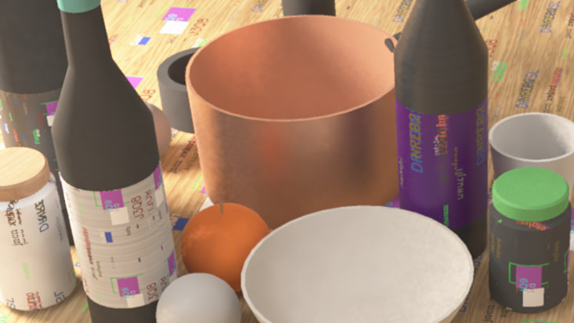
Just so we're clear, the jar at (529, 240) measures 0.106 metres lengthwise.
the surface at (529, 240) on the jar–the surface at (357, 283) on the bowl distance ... 0.147 metres.
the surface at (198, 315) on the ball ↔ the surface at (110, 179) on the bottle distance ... 0.112 metres.
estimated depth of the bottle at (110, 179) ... 0.913 metres.
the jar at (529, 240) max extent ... 0.106 metres.
